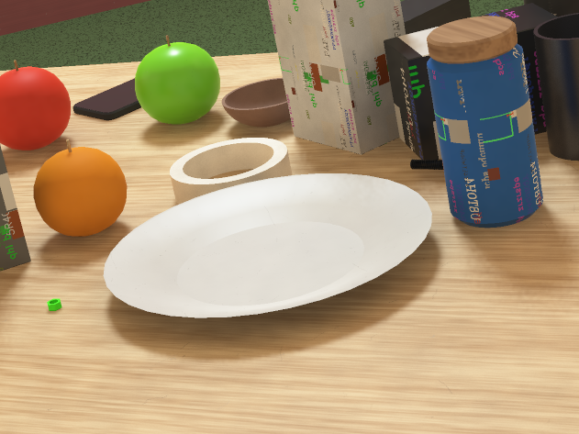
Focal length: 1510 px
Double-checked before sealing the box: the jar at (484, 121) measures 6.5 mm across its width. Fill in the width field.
That 6.5 mm doesn't fit this picture. I'd estimate 6.5 centimeters.

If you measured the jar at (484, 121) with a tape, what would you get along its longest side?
14.6 centimeters

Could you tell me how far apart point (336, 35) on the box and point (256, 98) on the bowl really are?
20.1 centimeters

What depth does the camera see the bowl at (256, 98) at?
140.5 centimeters

